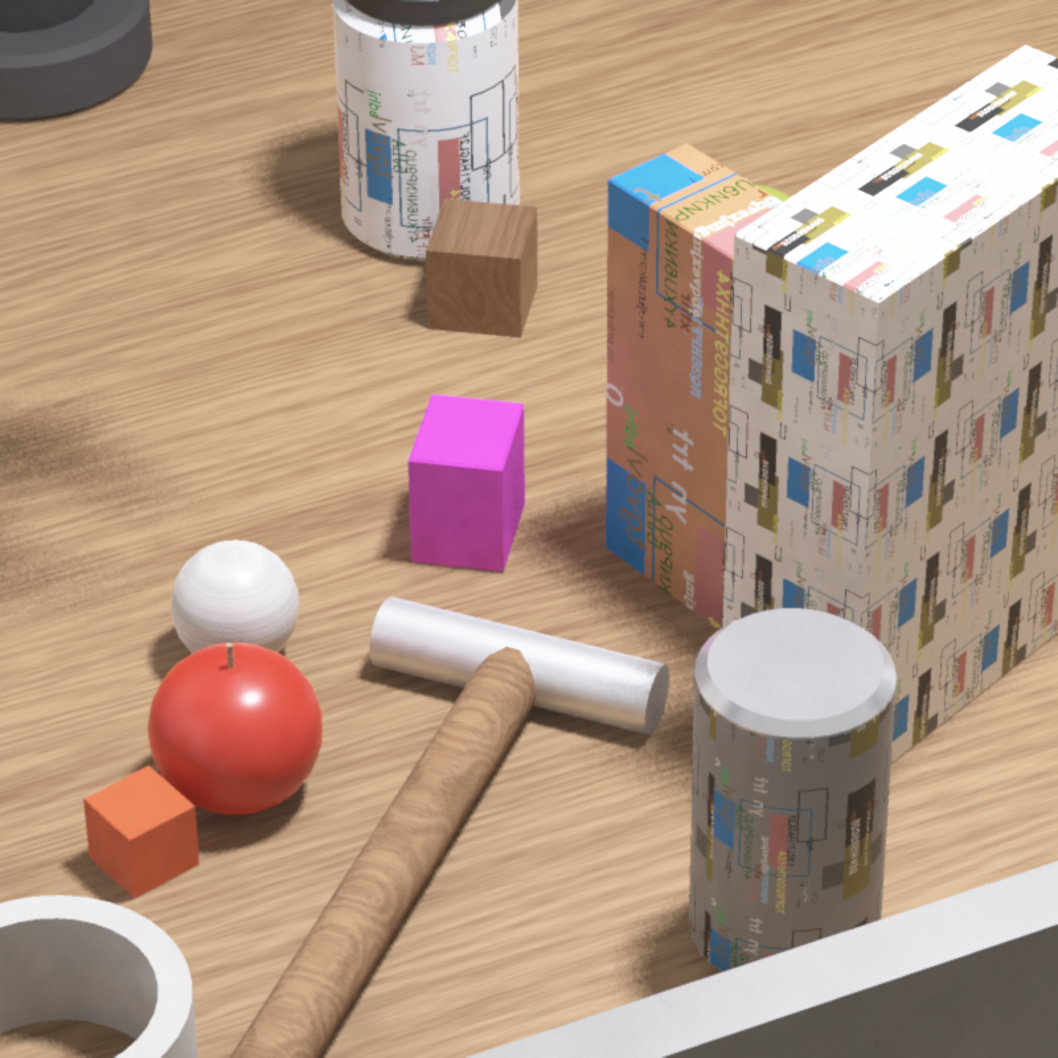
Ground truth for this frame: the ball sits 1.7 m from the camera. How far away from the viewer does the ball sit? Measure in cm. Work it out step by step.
Depth = 170.0 cm (your figure)
So the depth is 170.0 cm.
